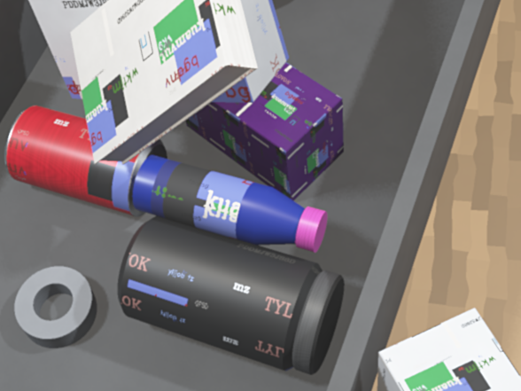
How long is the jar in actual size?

15.7 centimeters

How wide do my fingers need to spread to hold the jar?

7.6 centimeters

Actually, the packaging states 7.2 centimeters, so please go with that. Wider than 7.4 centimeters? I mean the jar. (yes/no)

no

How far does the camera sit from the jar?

62 centimeters

